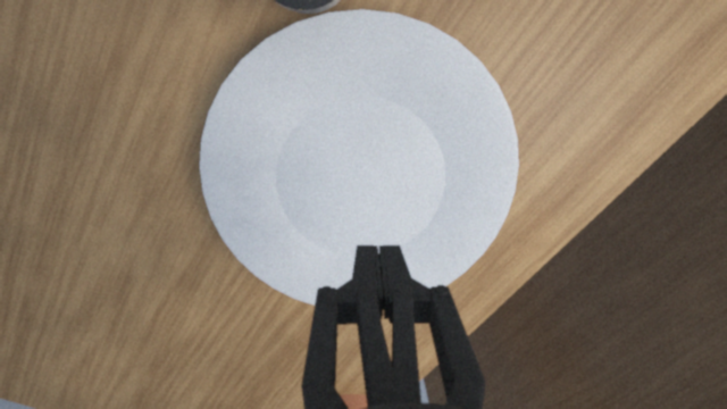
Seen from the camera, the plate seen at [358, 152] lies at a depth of 20 cm.
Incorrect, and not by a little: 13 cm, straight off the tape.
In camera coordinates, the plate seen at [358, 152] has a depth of 13 cm.
